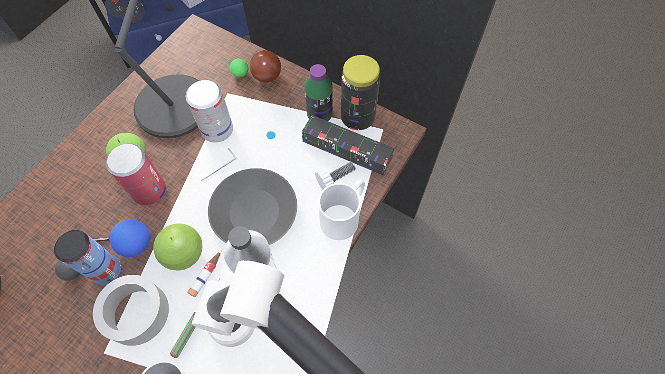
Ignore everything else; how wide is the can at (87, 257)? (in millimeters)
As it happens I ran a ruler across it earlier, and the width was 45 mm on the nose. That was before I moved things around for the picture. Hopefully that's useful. 45 mm
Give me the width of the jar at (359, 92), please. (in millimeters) 57 mm
